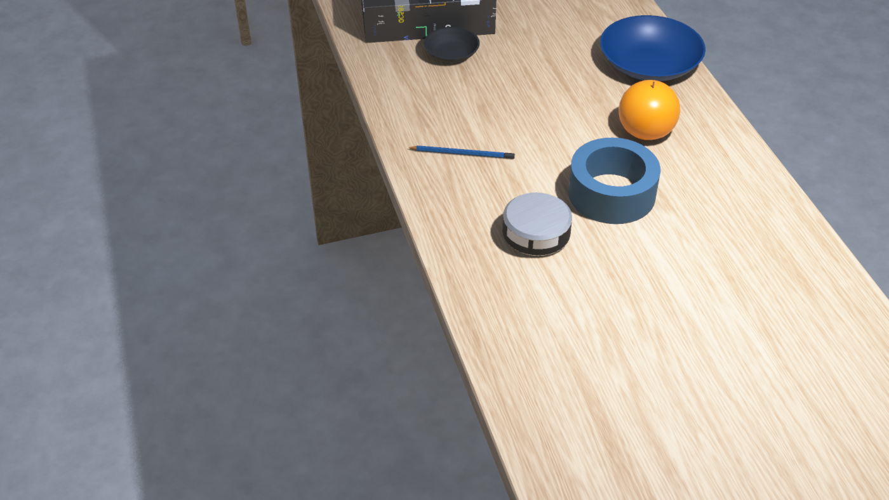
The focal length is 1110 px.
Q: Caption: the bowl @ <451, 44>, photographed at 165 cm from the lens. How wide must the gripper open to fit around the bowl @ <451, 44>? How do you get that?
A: Distance from the camera = 165.0 cm (your figure)
Endpoints: (424, 44), (479, 44)
Span in pixels = 479 - 424 = 55 px
True span = distance from the camera · span in pixels / focal length = 165.0 · 55 / 1110 = 8.2 cm
